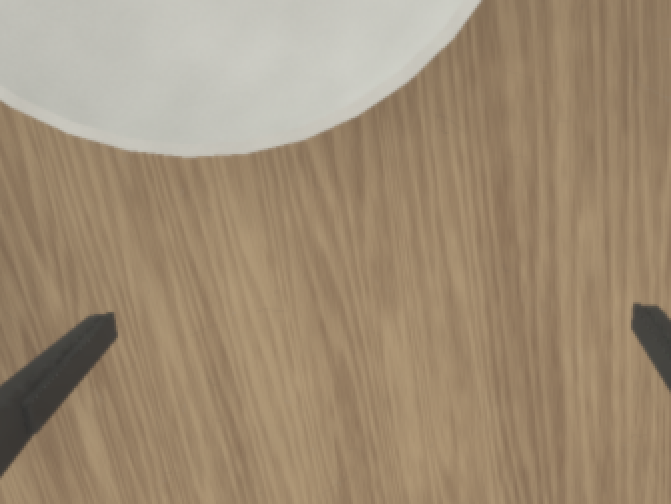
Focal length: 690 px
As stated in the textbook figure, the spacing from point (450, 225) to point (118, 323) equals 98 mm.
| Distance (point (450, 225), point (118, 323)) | 98 mm |
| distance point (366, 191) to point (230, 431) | 86 mm |
